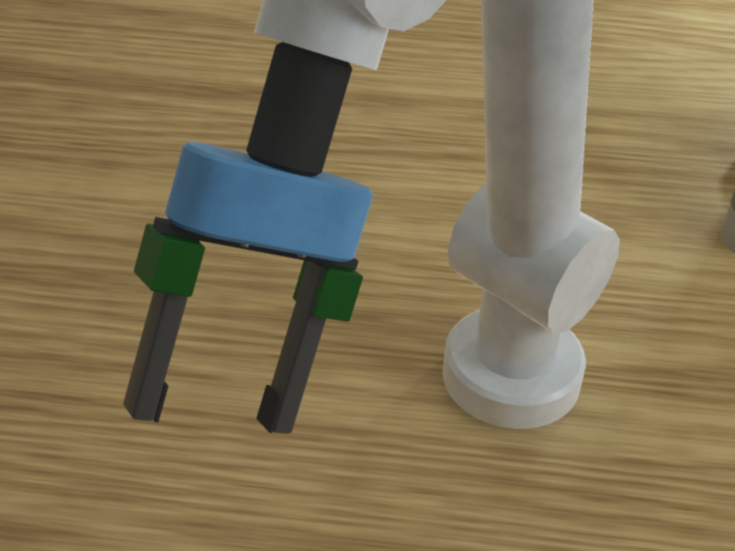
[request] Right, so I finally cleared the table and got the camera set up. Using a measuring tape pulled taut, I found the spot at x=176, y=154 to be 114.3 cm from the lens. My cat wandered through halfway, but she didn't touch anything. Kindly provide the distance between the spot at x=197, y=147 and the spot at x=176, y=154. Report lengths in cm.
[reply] Around 59.2 cm.
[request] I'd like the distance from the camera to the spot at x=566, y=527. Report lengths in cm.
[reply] Around 81.1 cm.
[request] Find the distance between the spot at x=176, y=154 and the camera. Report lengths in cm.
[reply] 114.3 cm.
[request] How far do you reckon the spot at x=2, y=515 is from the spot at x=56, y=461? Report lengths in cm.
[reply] Around 5.8 cm.
